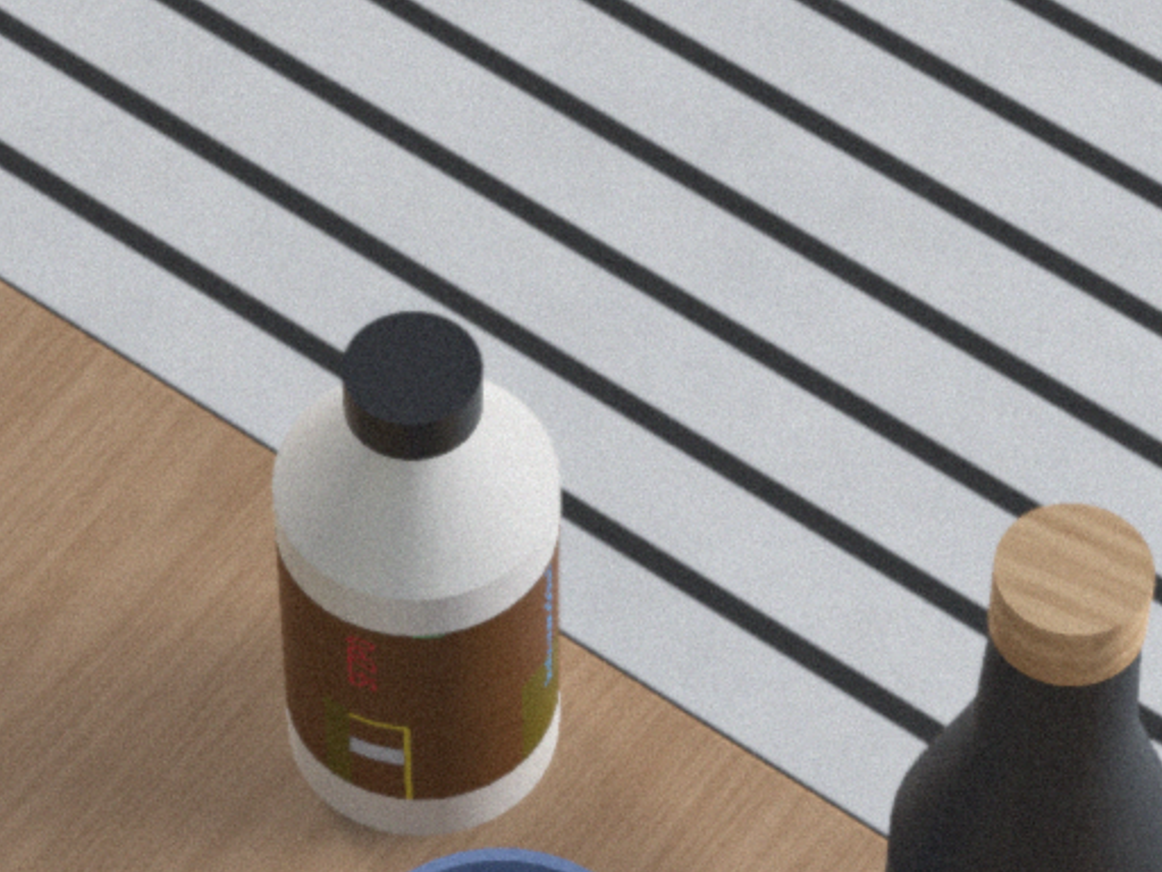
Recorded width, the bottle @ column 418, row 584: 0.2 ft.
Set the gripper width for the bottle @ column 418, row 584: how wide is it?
0.2 ft
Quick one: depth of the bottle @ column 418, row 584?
4.1 ft
